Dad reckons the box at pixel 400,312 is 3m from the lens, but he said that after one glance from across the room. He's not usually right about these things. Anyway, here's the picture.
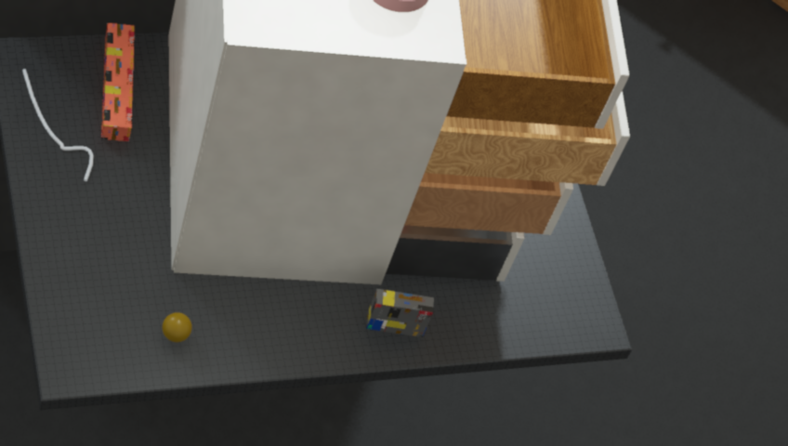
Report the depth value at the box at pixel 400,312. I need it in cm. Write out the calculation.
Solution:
True size ≈ 9.3 cm
Edges: (369, 308), (430, 317)
Size in pixels = √((430 − 369)² + (317 − 308)²) = 62 px
Focal length ≈ 2060 px
Depth = focal length × true size ÷ size in pixels = 2060 × 9.3 ÷ 62 = 309.0 cm
